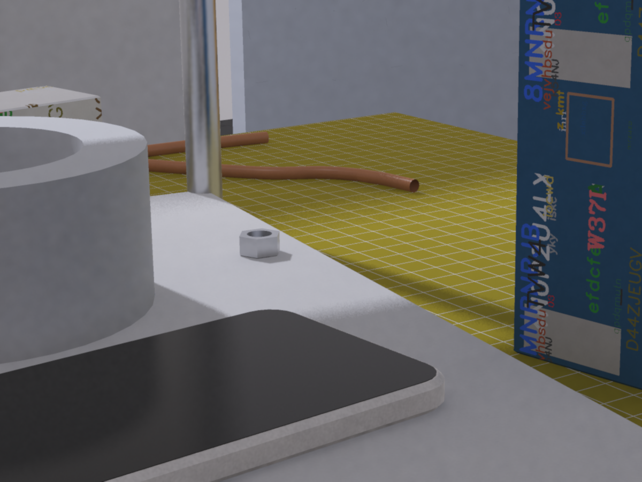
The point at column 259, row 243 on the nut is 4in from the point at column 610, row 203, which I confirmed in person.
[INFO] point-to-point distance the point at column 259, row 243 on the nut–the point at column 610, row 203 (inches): 4
